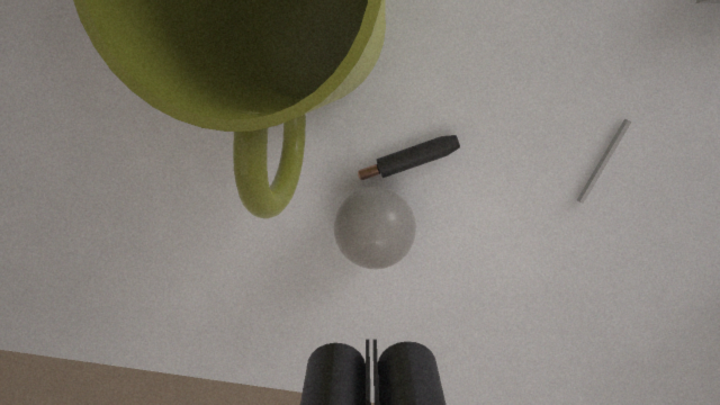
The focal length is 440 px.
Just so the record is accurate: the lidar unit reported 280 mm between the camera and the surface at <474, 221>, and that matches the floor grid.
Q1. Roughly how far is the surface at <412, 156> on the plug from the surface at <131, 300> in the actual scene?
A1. 219 mm

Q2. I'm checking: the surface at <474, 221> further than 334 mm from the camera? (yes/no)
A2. No

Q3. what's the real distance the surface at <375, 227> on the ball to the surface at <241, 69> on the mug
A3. 114 mm

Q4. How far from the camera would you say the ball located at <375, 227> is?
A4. 235 mm

